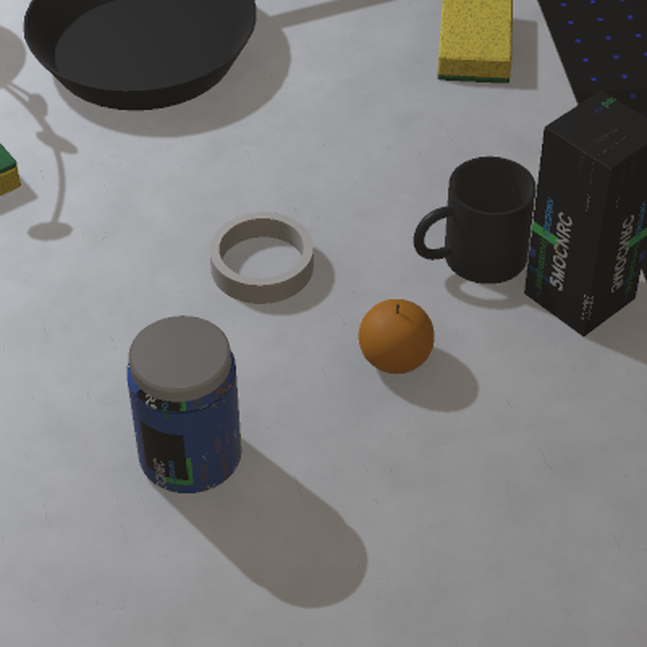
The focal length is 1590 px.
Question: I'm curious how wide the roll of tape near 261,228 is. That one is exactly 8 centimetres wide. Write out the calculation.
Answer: True span: about 8.0 cm (from the question)
Answer: 8.0 cm
